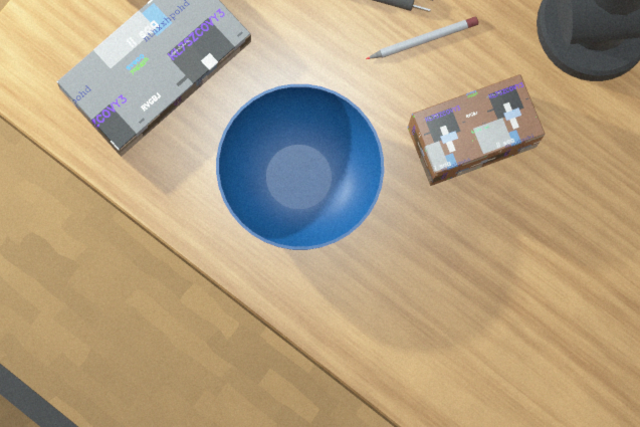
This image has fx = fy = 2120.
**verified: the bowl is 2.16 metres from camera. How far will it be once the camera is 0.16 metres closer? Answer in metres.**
2 metres

